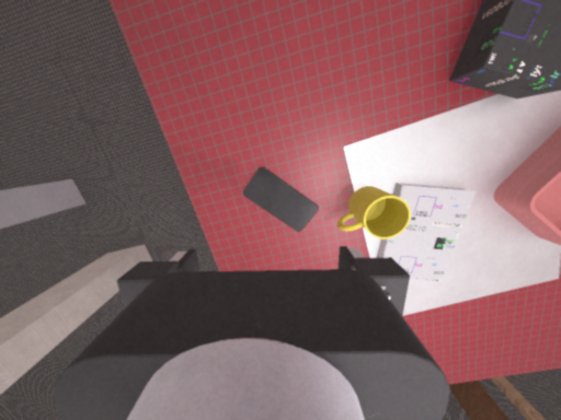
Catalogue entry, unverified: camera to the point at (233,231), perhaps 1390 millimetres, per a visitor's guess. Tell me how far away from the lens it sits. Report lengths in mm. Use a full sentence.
In camera coordinates, the point at (233,231) has a depth of 428 millimetres.

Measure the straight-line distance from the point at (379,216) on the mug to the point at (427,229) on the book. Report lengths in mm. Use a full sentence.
The distance from the point at (379,216) on the mug to the point at (427,229) on the book is 91 millimetres.

